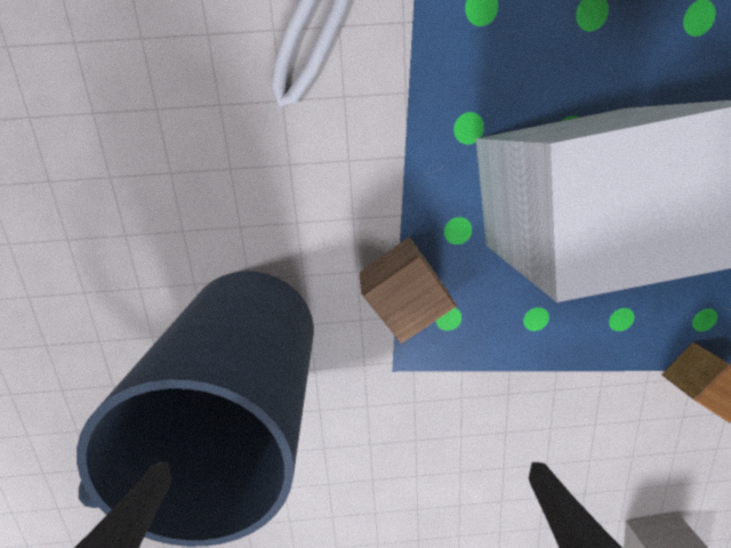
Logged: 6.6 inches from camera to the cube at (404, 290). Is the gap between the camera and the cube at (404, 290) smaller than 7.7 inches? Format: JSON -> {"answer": true}
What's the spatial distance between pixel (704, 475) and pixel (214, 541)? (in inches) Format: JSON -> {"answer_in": 11.1}
